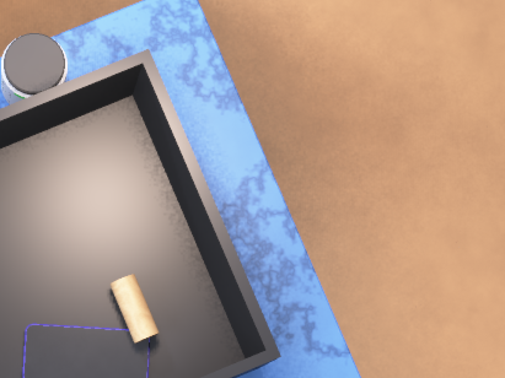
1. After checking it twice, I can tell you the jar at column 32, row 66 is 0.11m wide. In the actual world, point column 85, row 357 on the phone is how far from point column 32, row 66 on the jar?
Straight line: 0.51m.
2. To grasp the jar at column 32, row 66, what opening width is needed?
That's given as 0.11m.
